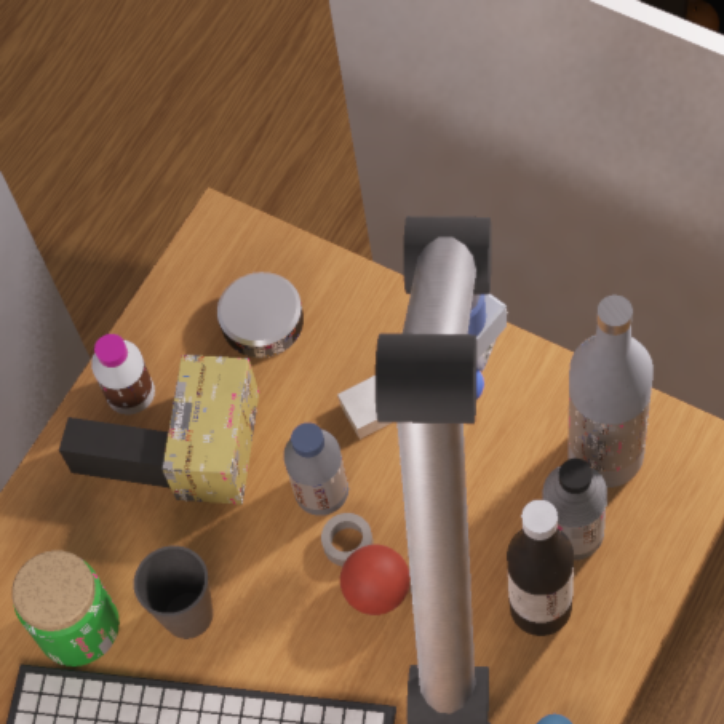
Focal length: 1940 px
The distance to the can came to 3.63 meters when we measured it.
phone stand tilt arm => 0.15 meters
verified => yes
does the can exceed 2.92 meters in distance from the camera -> yes
